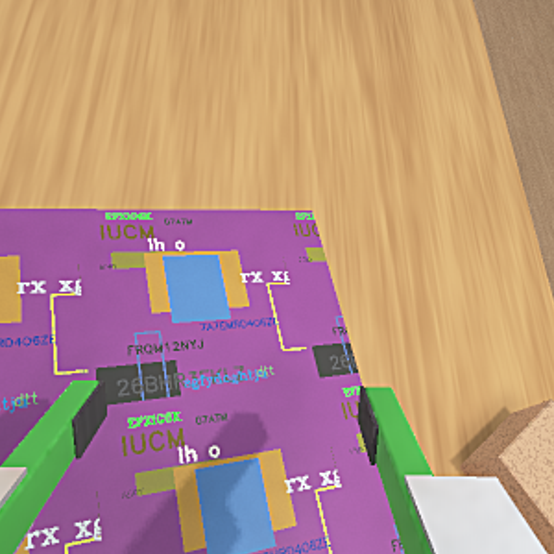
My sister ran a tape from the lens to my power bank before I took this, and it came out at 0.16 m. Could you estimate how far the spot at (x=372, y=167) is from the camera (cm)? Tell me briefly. That's 29.9 cm.
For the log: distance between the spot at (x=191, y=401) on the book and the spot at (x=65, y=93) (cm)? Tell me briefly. Close to 16.6 cm.
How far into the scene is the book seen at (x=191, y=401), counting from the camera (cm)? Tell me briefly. Somewhere near 18.3 cm.
